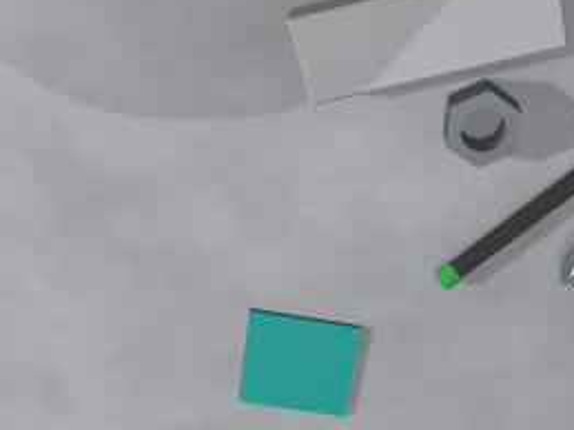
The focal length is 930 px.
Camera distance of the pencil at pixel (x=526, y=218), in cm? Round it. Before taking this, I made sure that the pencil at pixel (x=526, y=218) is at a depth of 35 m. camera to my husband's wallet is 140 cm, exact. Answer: It looks closer to 35 cm, so I'd double-check that 35 m.
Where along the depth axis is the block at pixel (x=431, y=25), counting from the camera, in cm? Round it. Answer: 31 cm
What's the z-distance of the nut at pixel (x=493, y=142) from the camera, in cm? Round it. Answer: 34 cm
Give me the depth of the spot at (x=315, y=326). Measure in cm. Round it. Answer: 39 cm
